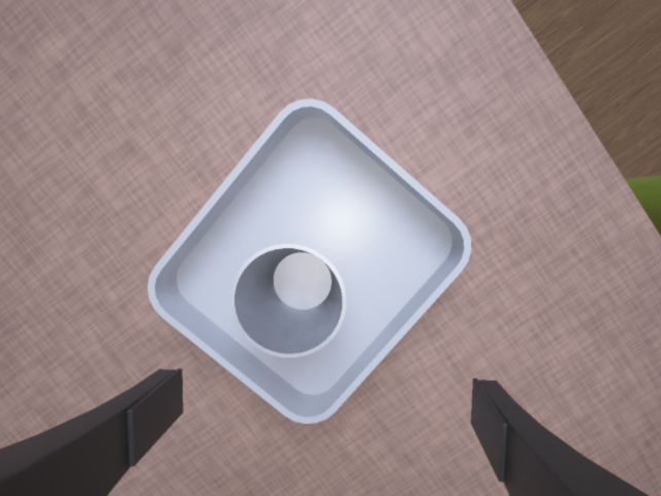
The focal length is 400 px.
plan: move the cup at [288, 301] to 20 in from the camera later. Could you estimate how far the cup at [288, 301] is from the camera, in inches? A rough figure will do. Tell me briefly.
Around 15 in.
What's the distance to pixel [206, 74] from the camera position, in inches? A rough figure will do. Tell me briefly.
Depth: 15 in.
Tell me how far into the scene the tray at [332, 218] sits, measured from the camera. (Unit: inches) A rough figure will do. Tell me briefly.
15 in or so.
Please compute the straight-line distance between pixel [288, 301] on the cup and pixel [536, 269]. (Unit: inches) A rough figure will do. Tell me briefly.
About 9 in.
